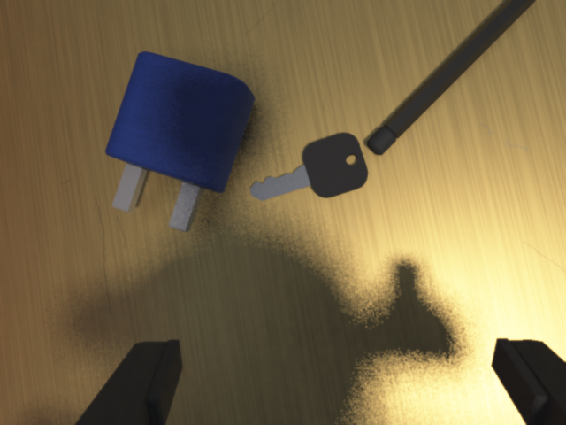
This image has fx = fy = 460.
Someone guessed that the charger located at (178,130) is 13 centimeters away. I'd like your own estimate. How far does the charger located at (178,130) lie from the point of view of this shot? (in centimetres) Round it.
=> 15 centimeters
